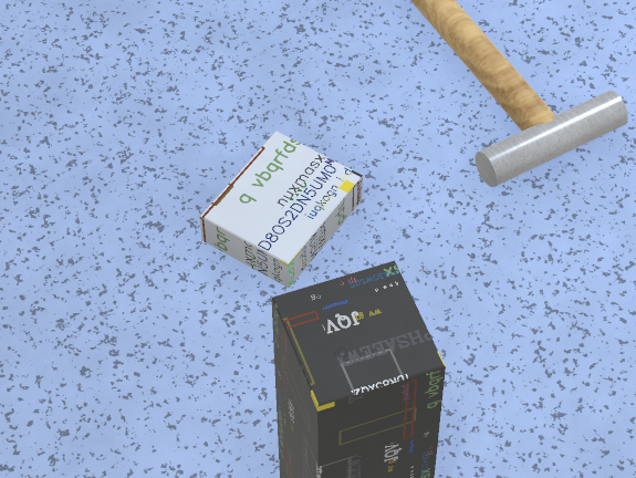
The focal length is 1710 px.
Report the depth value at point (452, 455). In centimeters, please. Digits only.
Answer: 106.4
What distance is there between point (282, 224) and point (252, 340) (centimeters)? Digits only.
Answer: 8.1
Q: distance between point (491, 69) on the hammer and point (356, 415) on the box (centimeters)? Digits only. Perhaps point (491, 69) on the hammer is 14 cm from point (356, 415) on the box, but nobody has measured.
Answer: 41.9
